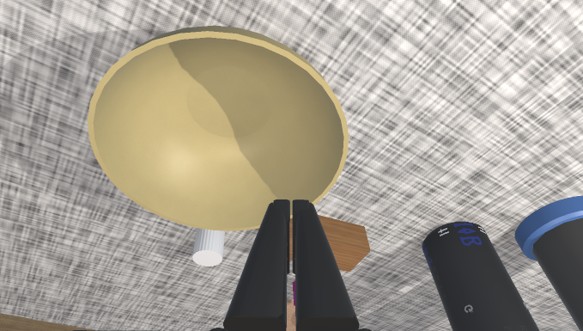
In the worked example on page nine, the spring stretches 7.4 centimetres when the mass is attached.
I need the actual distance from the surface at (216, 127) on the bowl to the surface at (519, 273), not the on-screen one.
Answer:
42.1 centimetres
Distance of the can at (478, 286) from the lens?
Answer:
32 centimetres
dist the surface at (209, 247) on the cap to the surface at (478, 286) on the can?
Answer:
24.4 centimetres
